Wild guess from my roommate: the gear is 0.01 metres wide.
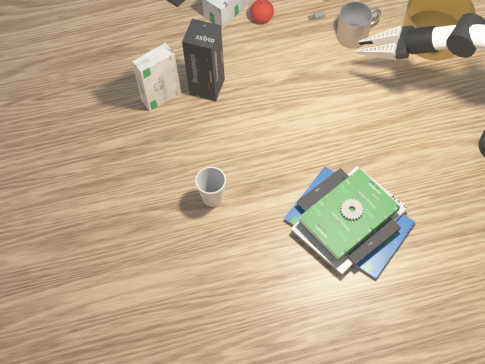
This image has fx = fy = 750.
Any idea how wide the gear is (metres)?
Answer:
0.05
